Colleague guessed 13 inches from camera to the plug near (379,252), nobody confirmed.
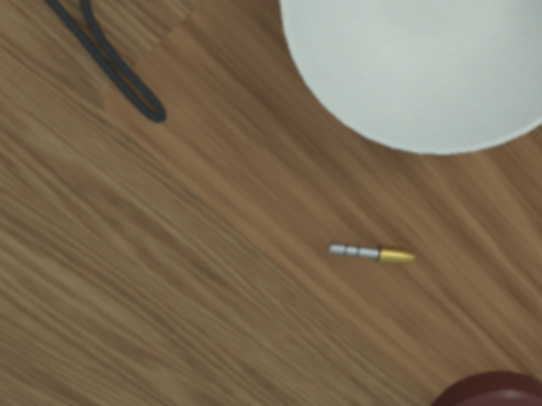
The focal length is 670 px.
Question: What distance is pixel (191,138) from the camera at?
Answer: 14.4 inches, roughly.

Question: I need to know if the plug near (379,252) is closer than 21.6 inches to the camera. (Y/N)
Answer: Y

